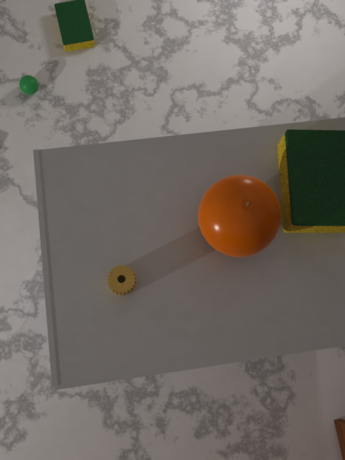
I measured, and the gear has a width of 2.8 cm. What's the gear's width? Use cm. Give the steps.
True size ≈ 2.8 cm (from the question)
Answer: 2.8 cm
